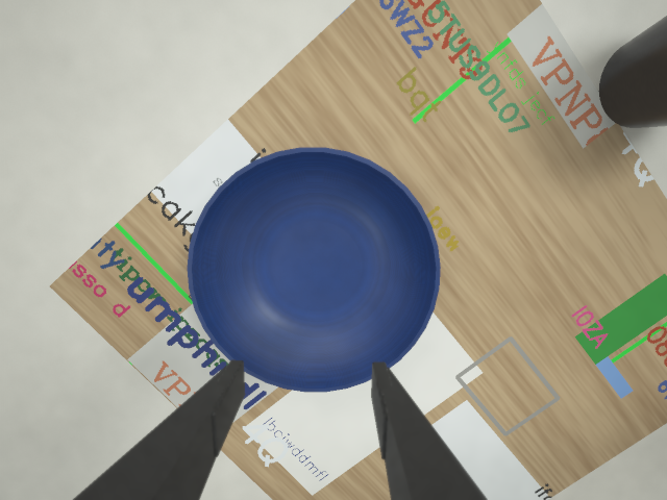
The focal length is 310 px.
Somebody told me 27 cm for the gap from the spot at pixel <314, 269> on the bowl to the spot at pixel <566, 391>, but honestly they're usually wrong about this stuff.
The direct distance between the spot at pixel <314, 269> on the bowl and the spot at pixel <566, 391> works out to 24 cm.
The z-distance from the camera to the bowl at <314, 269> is 24 cm.
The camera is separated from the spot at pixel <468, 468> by 28 cm.
